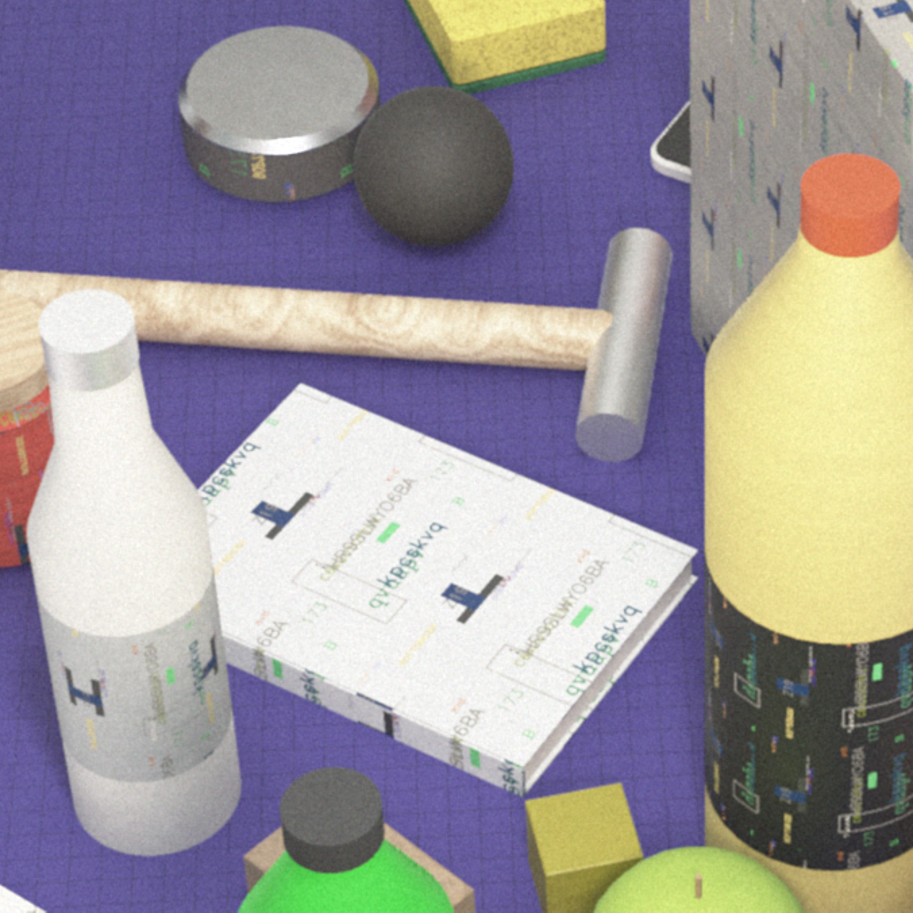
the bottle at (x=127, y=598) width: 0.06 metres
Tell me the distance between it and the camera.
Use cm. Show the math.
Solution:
Actual size = 6.0 cm (as stated)
Edges: (35, 584), (213, 559)
Size in pixels = sqrt((213 - 35)^2 + (584 - 559)^2) = 180 px
Focal length: about 3770 px
Depth = focal length * actual size / size in pixels = 3770 * 6.0 / 180 = 125.7 cm
